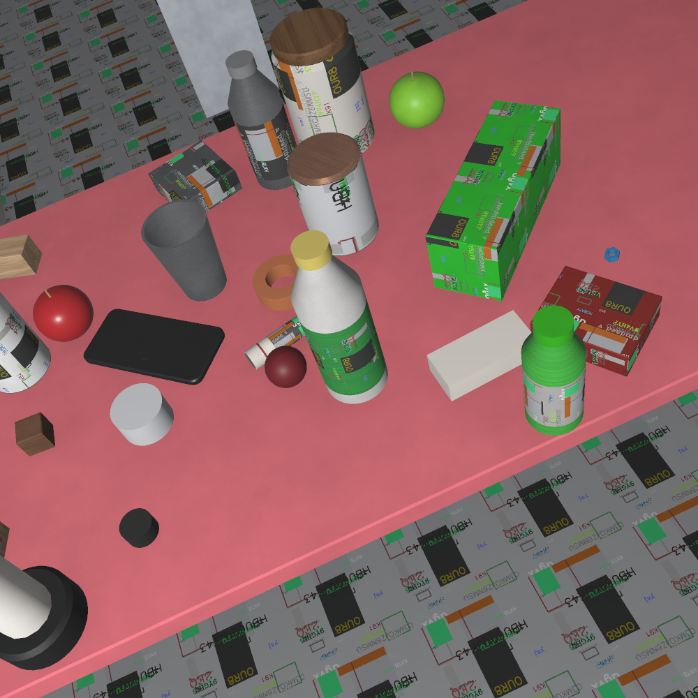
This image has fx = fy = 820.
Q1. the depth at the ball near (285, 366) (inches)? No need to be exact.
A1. 30 inches

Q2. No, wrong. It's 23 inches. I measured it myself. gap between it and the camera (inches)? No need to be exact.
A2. 23 inches

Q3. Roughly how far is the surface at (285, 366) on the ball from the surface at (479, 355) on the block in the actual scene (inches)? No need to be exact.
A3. 5 inches

